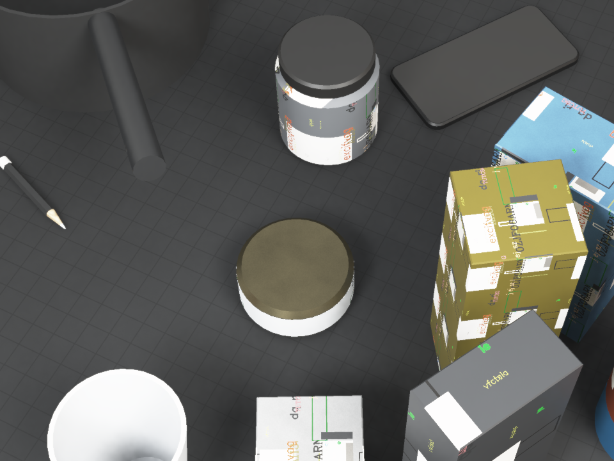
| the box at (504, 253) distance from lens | 63.1 cm |
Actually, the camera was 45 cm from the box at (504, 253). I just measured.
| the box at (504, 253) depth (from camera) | 45 cm |
